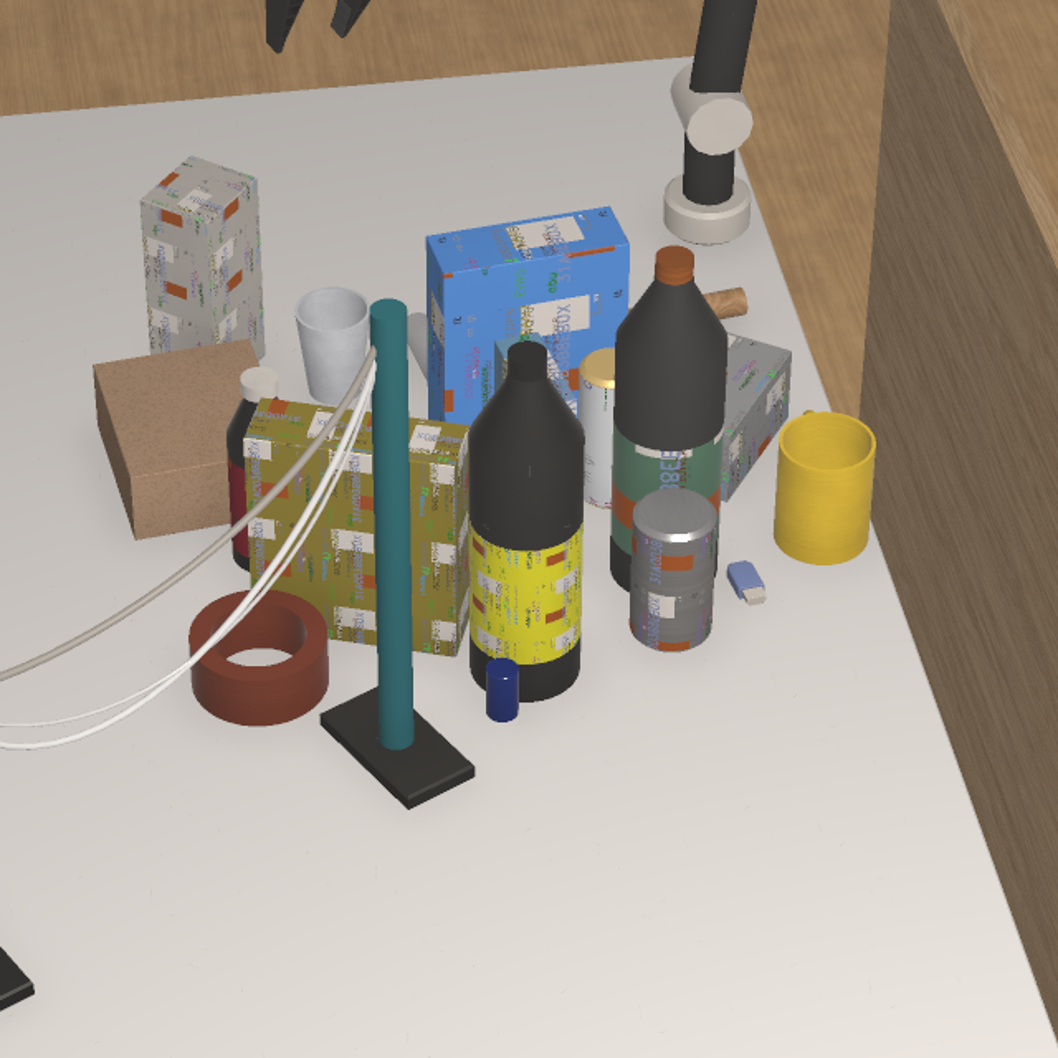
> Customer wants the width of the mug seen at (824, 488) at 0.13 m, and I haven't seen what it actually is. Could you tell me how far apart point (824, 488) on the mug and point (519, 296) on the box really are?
About 0.29 m
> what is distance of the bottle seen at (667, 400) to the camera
About 3.08 m
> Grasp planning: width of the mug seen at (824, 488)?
About 0.08 m
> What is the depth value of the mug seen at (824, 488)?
About 3.19 m
